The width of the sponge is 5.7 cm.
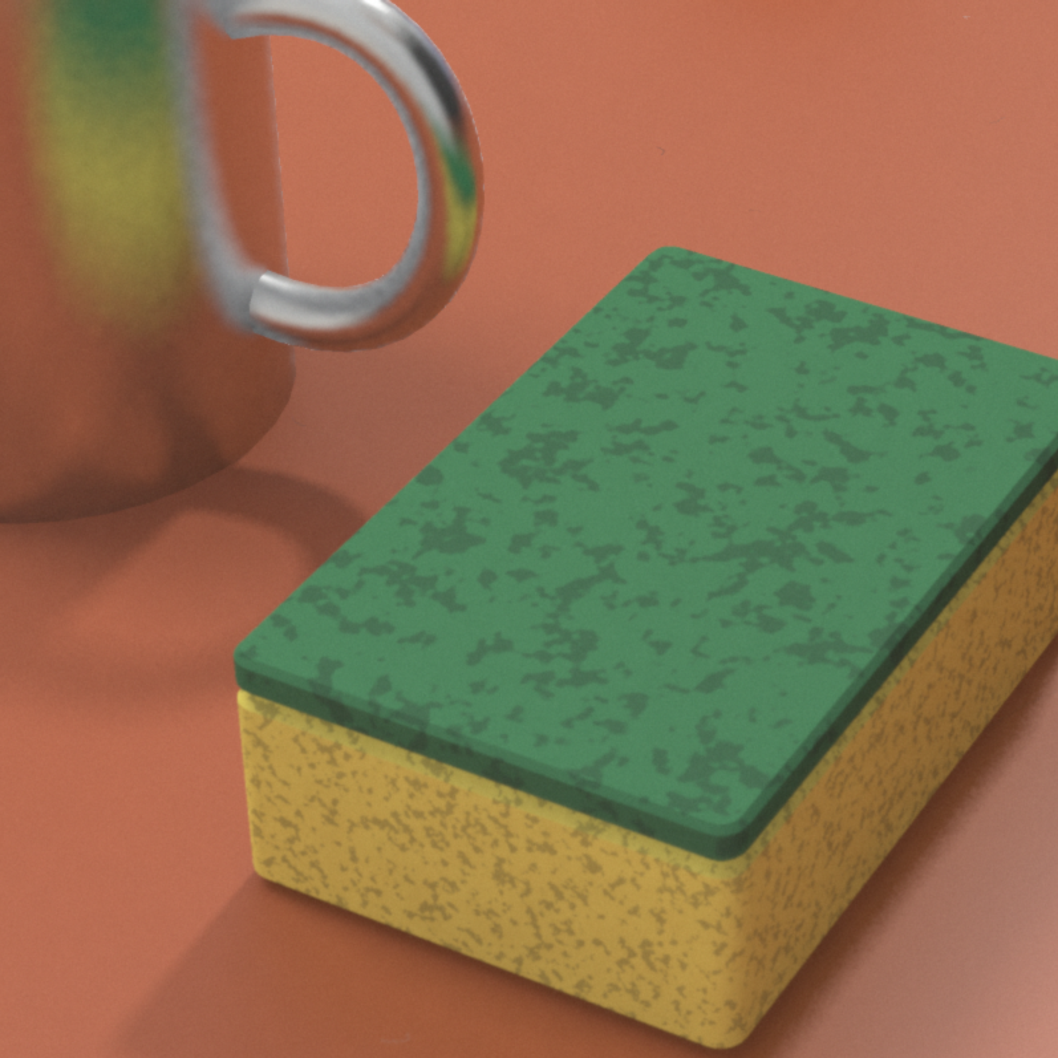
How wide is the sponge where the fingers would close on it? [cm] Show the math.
Physical size = 5.7 cm, as given
So the width is 5.7 cm.
